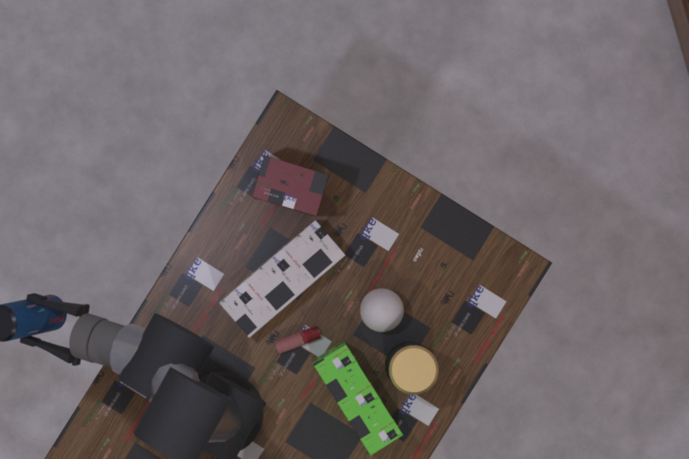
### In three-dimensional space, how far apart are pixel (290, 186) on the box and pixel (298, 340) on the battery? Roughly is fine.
About 0.3 m, straight-line.

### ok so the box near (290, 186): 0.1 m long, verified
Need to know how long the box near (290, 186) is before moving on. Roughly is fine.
0.1 m end to end.

